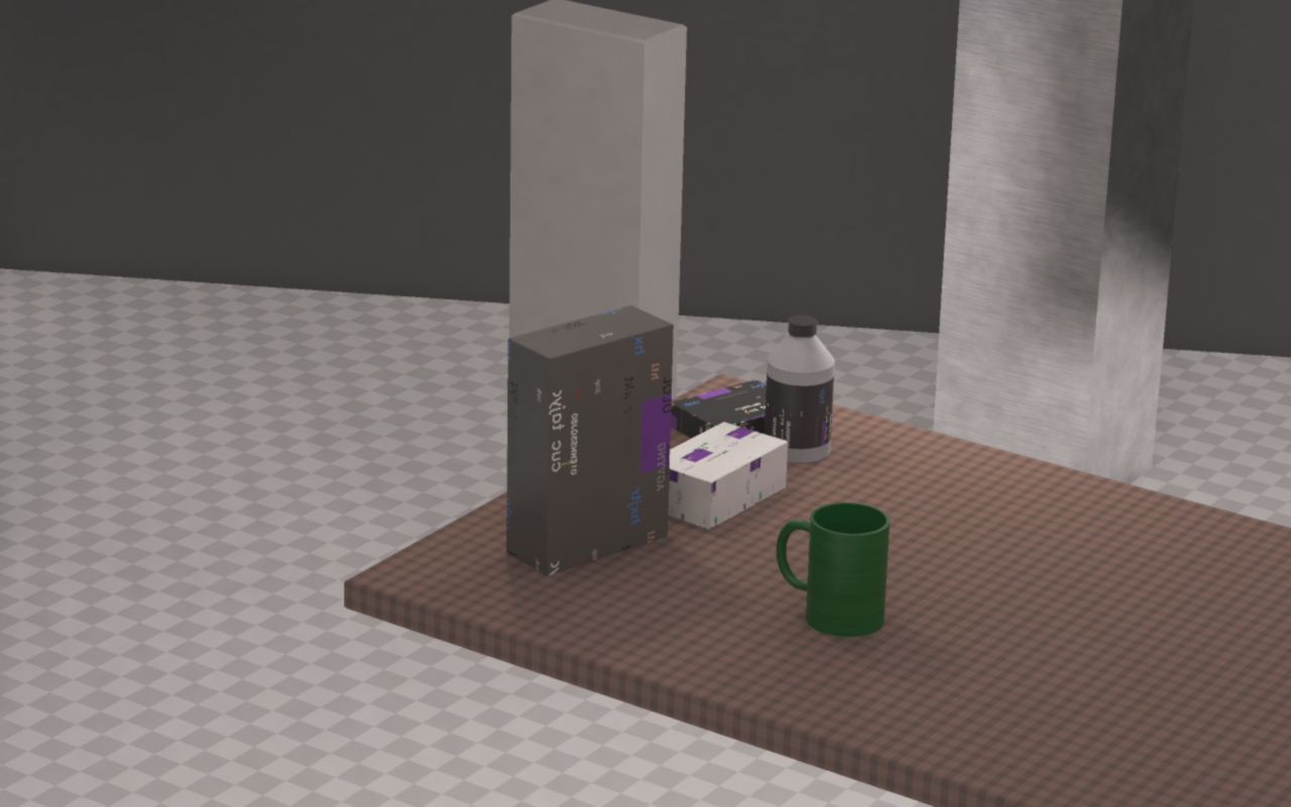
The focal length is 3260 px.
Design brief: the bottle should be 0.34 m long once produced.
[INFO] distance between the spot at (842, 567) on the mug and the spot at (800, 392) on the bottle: 0.4 m
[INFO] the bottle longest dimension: 0.15 m
